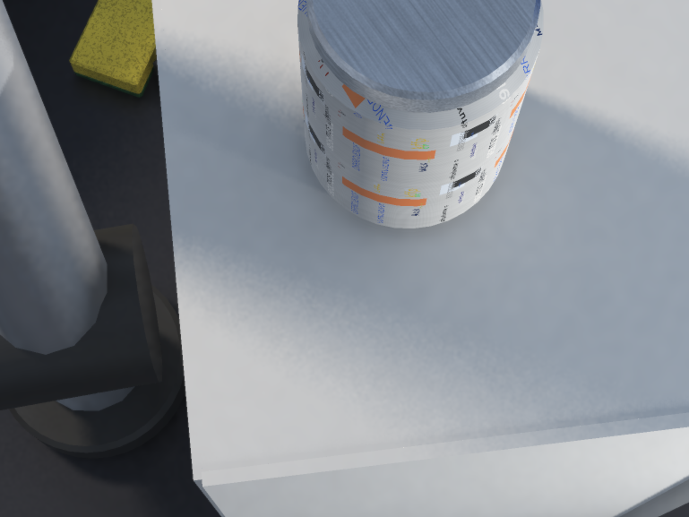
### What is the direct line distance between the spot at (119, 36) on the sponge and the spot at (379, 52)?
62.8 centimetres

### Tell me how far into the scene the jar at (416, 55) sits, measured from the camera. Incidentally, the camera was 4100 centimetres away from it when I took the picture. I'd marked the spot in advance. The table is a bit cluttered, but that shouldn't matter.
It looks closer to 45.6 centimetres, so I'd double-check that 4100 centimetres.

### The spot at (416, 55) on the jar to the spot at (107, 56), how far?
62.8 centimetres

